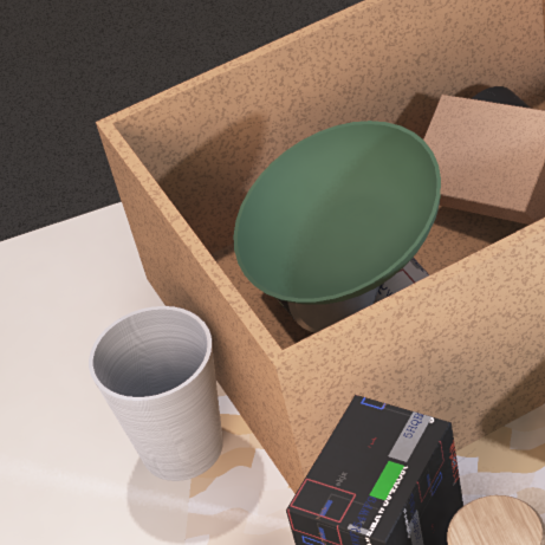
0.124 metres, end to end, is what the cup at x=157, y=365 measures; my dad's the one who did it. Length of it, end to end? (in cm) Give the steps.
True size ≈ 12.4 cm, as given
So the length is 12.4 cm.
